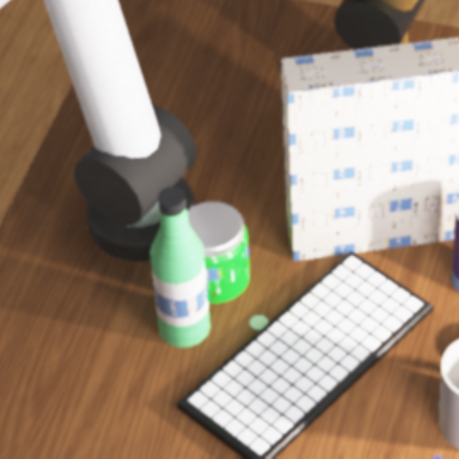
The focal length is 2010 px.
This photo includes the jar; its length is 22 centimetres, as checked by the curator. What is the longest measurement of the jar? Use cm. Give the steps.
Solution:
Actual size = 22.0 cm (as stated)
There's nothing to calculate: the length is 22.0 cm.
